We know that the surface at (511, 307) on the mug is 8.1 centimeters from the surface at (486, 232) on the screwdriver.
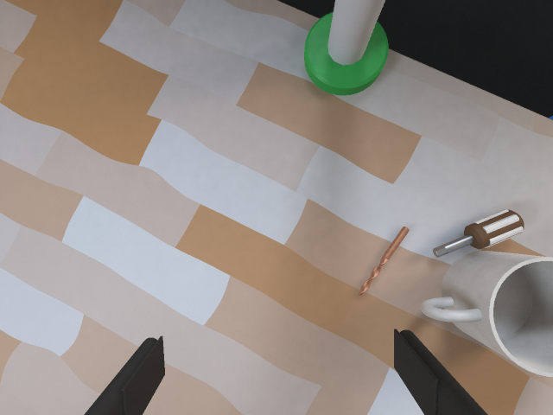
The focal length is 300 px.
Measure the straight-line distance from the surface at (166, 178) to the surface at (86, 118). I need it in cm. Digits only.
11.6
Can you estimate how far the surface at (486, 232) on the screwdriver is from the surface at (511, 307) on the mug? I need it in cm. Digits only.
8.1
